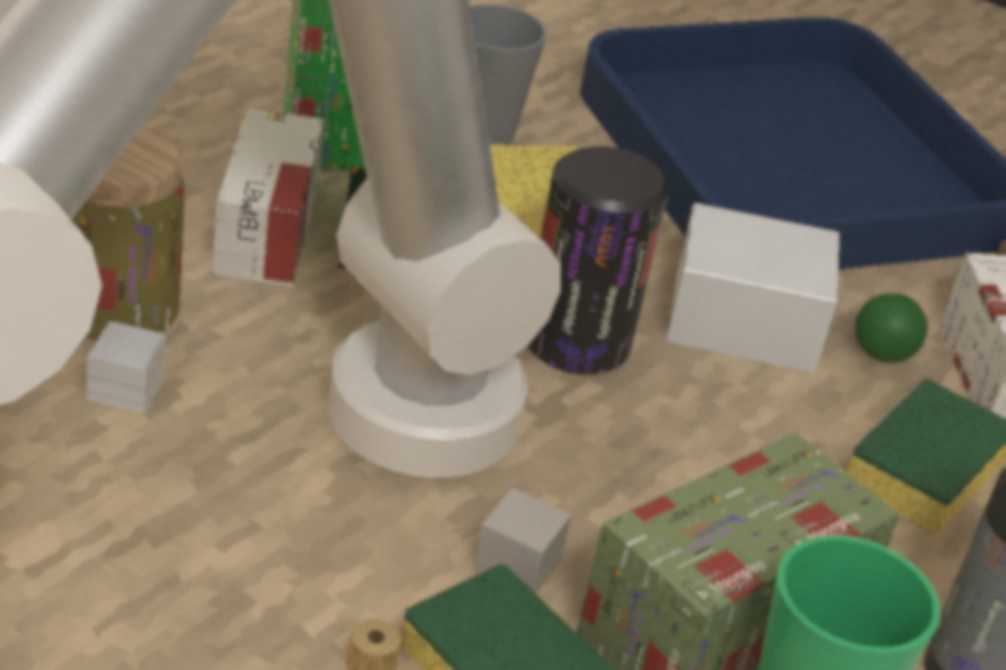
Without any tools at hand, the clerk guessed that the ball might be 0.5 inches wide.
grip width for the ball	1.7 inches
